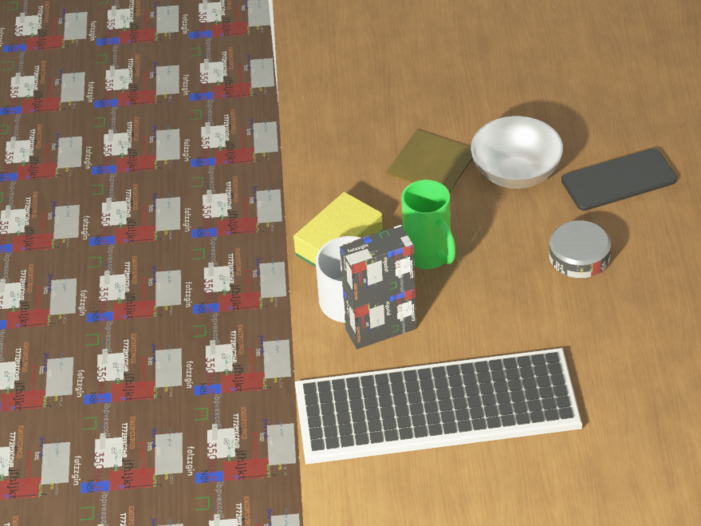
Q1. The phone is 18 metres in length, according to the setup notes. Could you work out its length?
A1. About 0.16 metres, going by the photo. Is 18 metres a typo?

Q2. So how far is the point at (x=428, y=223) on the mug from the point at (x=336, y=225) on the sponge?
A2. Around 0.15 metres, point to point.

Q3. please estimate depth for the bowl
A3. Depth: 3.01 metres.

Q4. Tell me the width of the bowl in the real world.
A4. Just about 0.13 metres.

